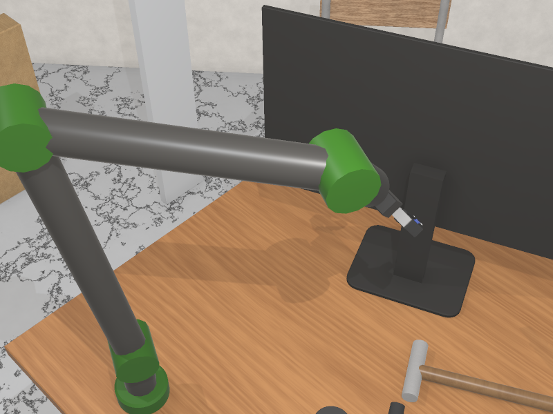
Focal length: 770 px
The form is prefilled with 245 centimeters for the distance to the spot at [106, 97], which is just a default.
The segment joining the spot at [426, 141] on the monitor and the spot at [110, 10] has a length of 239 centimeters.
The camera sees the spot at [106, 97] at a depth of 337 centimeters.
